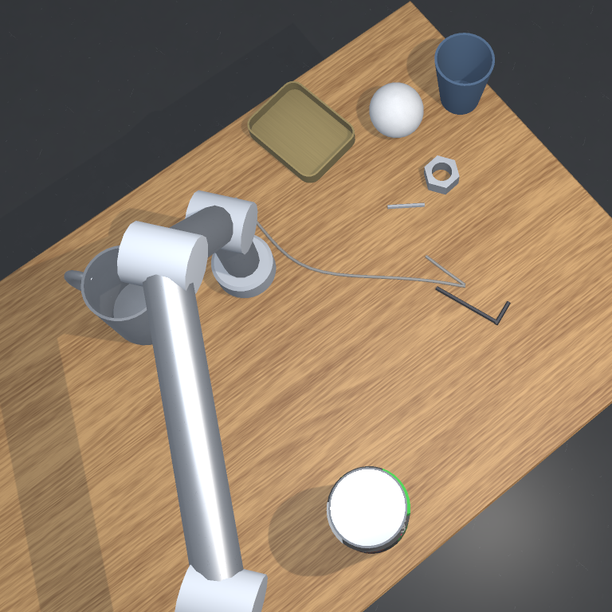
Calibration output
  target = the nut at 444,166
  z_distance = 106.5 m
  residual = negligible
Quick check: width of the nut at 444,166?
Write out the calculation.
106.5 m can't be right, so I'll go by the picture.
Distance from the camera ≈ 106.5 cm
Edge pixels: (424, 170), (458, 179)
Apparent span = √((458 - 424)² + (179 - 170)²) = 35 px
Focal length ≈ 880 px
Real span = distance from the camera · apparent span / focal length = 106.5 · 35 / 880 = 4.2 cm
